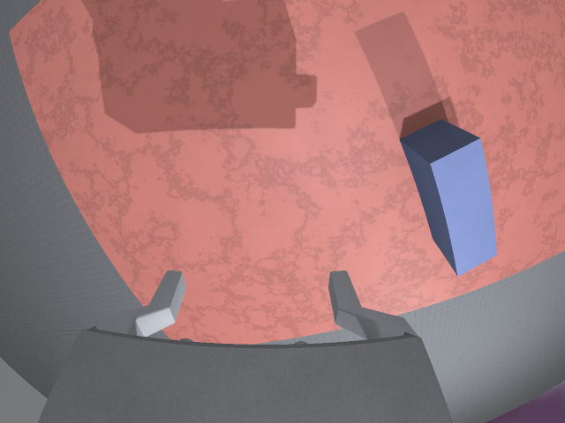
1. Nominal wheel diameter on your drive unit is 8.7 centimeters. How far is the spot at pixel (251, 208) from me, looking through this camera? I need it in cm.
30.6 centimeters
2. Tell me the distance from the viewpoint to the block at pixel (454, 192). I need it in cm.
21.4 centimeters
